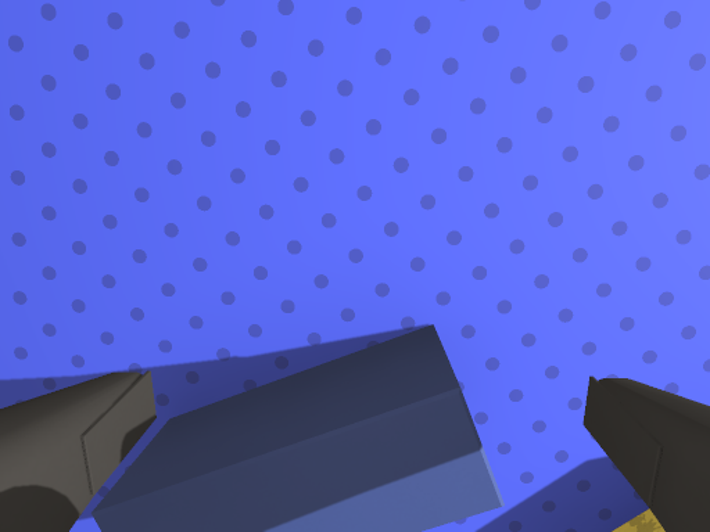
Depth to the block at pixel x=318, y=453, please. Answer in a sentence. The depth of the block at pixel x=318, y=453 is 0.099 m.
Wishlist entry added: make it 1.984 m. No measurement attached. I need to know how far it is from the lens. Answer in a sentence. In camera coordinates, the block at pixel x=318, y=453 has a depth of 0.099 m.
